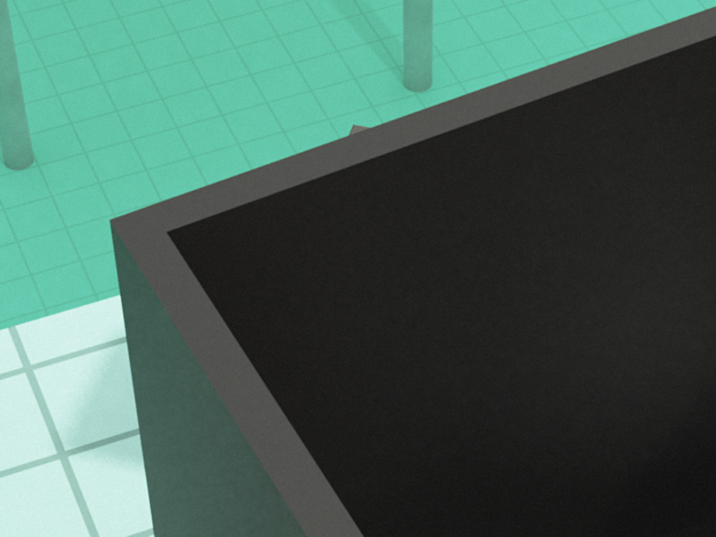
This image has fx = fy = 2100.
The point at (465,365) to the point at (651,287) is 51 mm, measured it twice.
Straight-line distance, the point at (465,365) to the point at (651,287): 51 mm.
